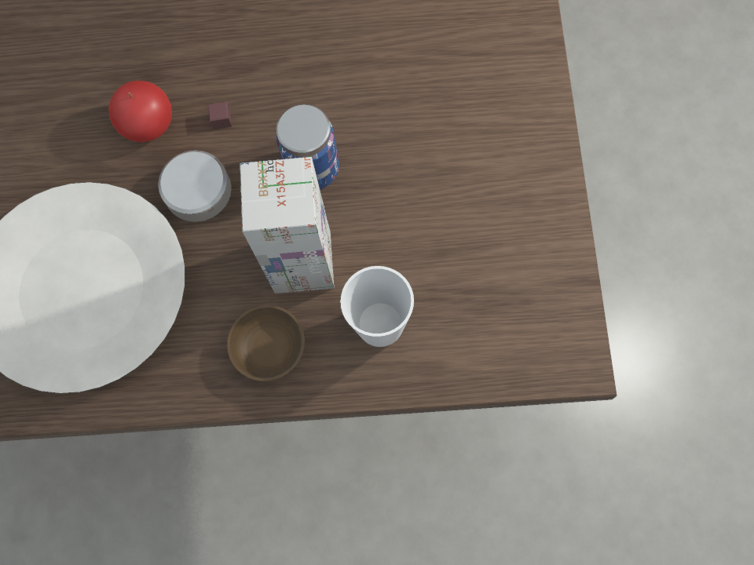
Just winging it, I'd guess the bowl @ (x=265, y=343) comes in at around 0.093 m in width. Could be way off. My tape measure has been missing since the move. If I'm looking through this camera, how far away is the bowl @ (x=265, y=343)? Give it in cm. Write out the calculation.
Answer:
Real size ≈ 9.0 cm
Edges: (227, 342), (304, 342)
Apparent size = 304 − 227 = 77 px
Focal length ≈ 860 px
Depth = focal length × real size ÷ apparent size = 860 × 9.0 ÷ 77 = 100.5 cm
